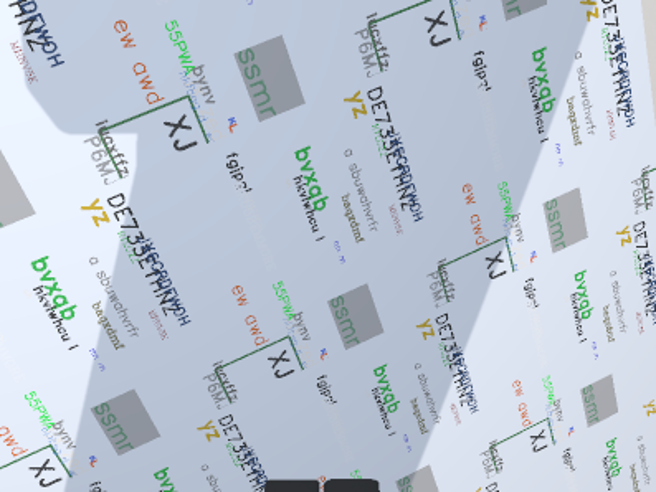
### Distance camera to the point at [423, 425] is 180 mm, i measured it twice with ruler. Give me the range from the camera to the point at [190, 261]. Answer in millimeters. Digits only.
147

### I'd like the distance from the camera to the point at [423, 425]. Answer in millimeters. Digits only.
180

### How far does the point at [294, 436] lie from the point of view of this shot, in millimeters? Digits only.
169

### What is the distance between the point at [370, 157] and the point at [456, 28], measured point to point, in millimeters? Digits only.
34

